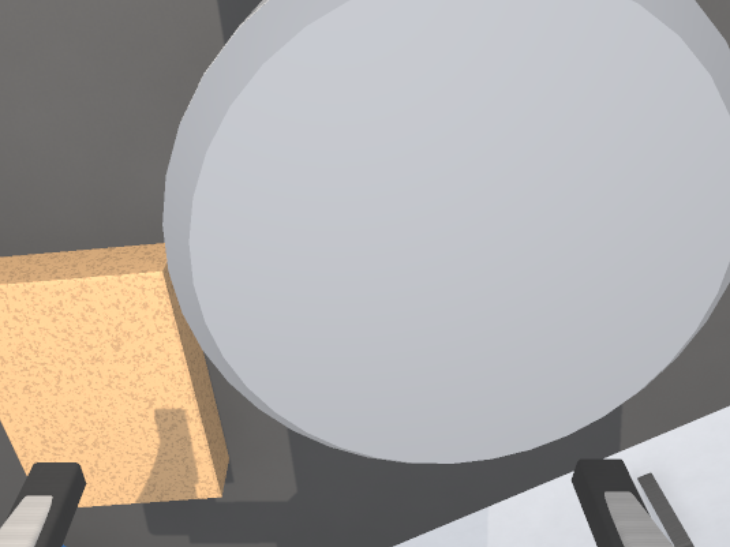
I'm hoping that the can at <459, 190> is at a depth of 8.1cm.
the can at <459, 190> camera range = 7.3cm.
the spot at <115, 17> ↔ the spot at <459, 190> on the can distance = 13.1cm.
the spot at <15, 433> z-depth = 20.2cm.
